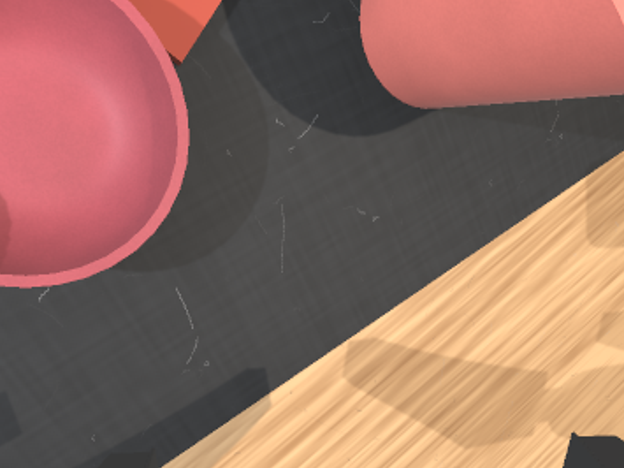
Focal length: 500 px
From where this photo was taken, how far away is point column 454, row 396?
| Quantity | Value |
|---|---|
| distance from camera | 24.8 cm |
24.8 cm.

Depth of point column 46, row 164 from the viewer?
About 16.6 cm.

